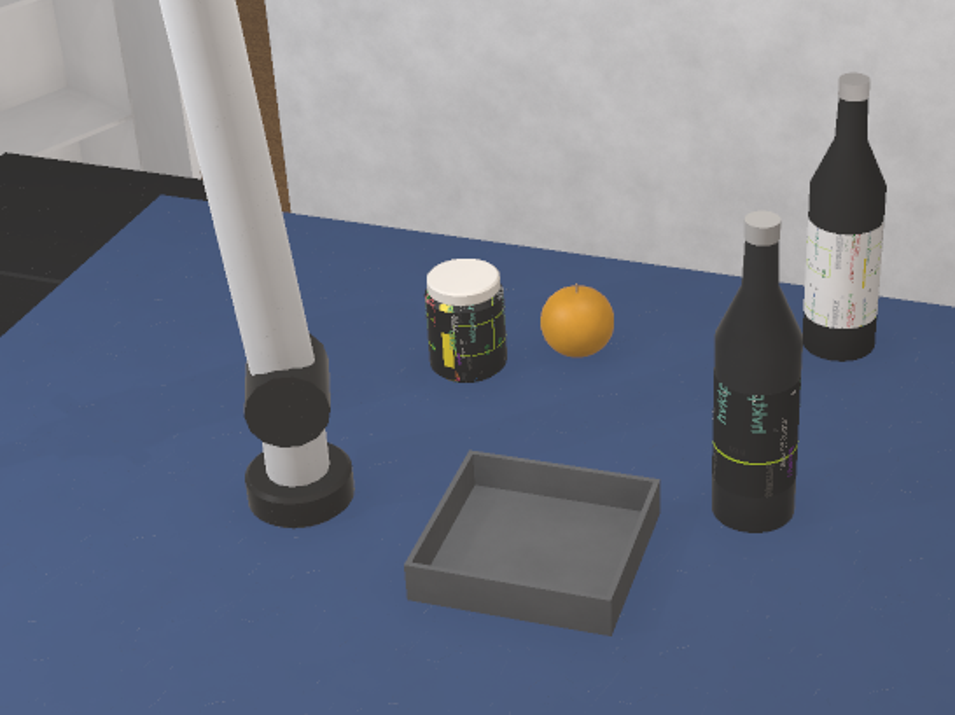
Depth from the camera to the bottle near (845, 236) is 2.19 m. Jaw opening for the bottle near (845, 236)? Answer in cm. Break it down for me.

Depth = 219.0 cm (as stated)
Endpoints: (808, 214), (884, 220)
Apparent span = √((884 − 808)² + (220 − 214)²) = 76 px
Focal length ≈ 1750 px
Actual span = depth × apparent span ÷ focal length = 219.0 × 76 ÷ 1750 = 9.5 cm
